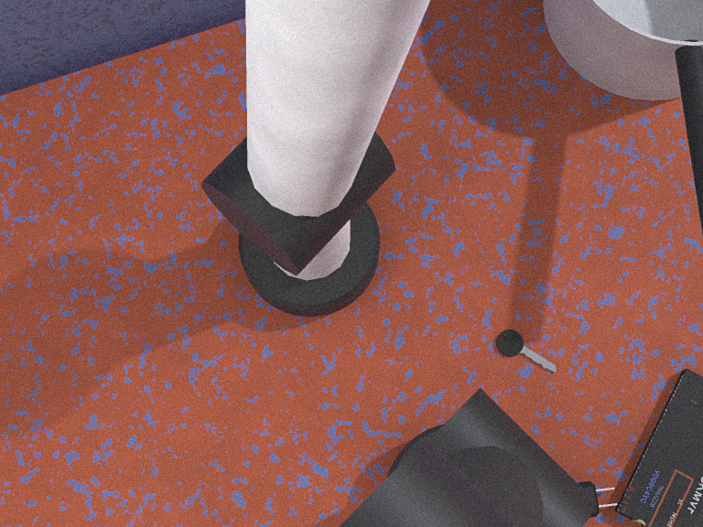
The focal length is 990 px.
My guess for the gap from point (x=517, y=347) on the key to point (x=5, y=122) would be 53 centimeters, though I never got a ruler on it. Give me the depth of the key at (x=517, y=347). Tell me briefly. Roughly 84.7 centimeters.
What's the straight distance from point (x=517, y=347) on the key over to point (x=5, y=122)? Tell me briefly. About 50.6 centimeters, straight-line.
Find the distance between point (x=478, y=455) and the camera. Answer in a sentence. It's roughly 55.8 centimeters from the lens.
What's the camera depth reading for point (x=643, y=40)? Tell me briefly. 80.6 centimeters, roughly.
